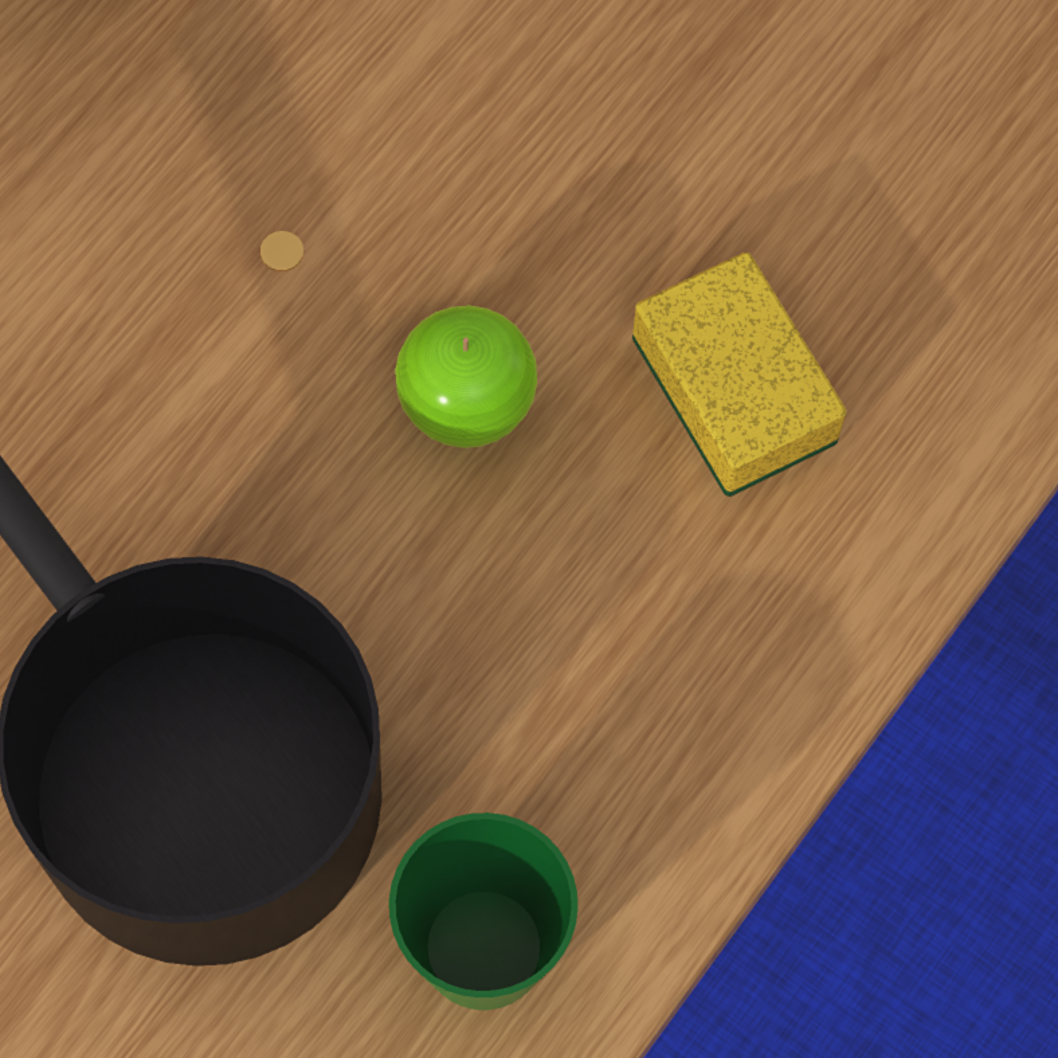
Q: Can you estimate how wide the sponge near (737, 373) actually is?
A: Close to 0.07 m.
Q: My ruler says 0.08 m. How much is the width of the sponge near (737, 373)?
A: It's 0.08 m, as stated.
